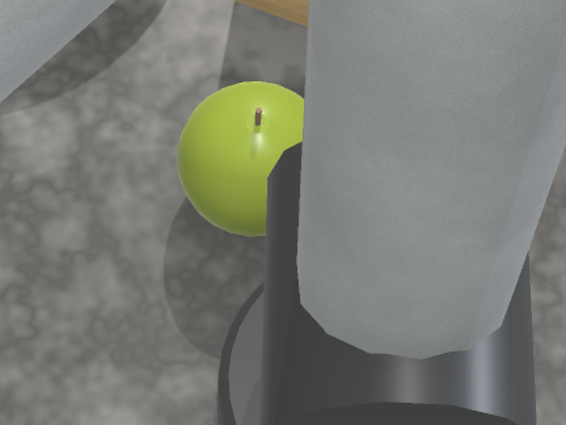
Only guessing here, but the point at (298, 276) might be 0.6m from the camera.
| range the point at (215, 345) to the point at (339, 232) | 0.22m |
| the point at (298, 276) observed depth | 0.52m |
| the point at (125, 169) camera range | 0.69m |
